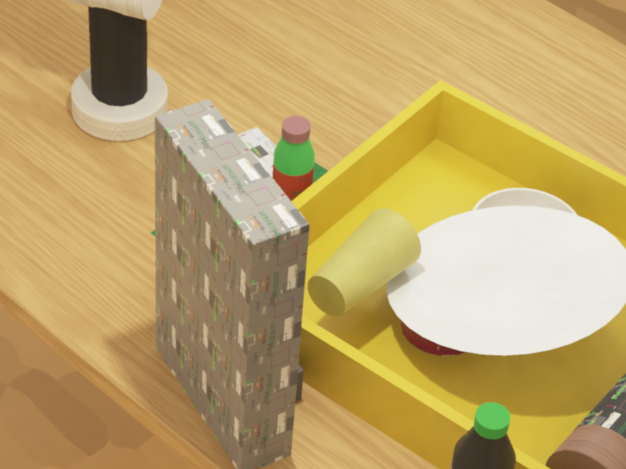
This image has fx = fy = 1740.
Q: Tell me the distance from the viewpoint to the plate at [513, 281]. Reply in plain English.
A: Its depth is about 1.77 m.
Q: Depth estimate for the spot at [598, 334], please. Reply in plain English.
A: 1.8 m or so.
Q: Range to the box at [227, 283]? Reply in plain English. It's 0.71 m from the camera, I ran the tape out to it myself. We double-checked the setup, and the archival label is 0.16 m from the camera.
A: The stated value is 0.71 m.
